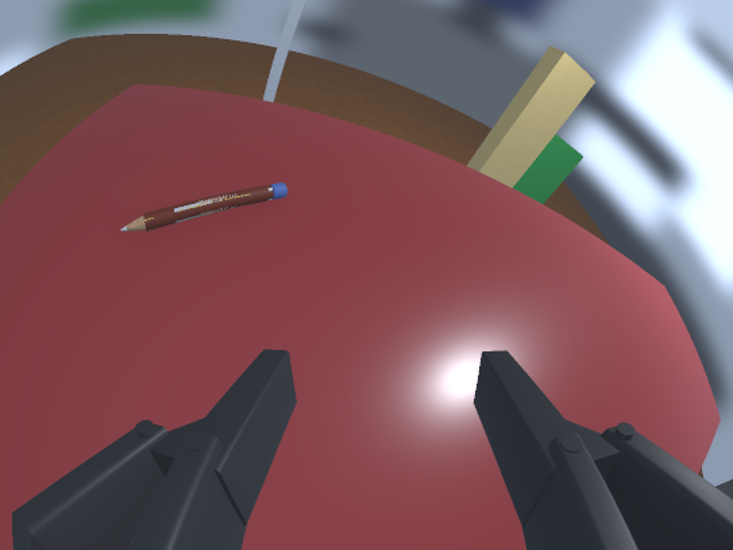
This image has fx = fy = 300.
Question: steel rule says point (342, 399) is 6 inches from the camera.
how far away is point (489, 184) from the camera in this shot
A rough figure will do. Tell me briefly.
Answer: Point (489, 184) has a depth from the camera of 17 inches.

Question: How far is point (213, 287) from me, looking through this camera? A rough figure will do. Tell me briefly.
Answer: The z-distance from the camera to point (213, 287) is 6 inches.

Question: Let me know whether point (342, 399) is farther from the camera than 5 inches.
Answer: Yes.

